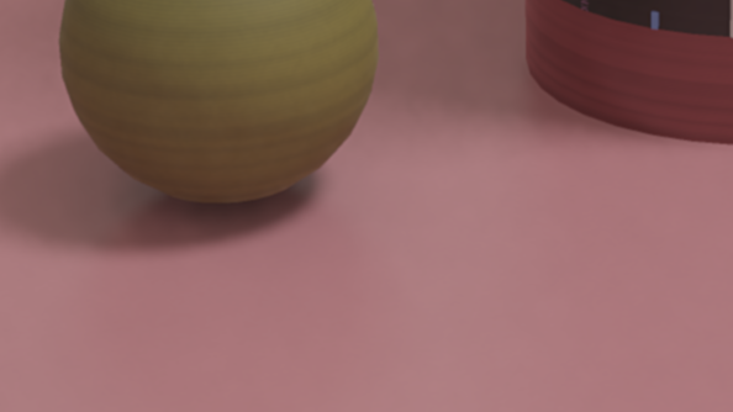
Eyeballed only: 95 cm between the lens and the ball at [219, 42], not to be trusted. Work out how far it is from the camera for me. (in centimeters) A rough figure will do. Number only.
34
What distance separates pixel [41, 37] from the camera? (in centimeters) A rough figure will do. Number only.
42
